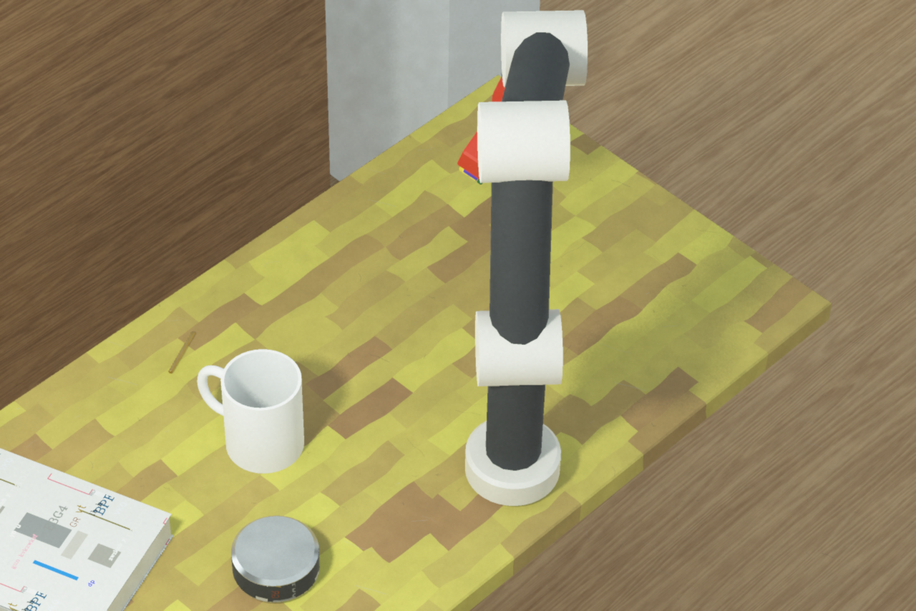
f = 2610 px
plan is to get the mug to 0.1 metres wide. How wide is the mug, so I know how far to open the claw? Around 0.08 metres across.
